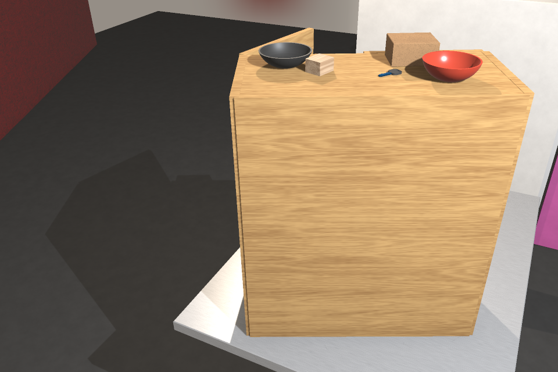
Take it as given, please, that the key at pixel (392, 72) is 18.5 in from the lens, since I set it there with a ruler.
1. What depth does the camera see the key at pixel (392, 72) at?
18.5 in
